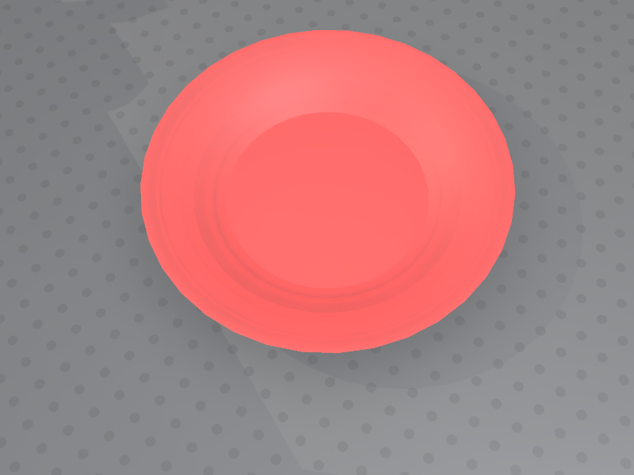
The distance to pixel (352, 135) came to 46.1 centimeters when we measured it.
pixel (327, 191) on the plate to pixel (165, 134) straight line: 9.2 centimeters
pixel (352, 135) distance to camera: 46.1 centimeters
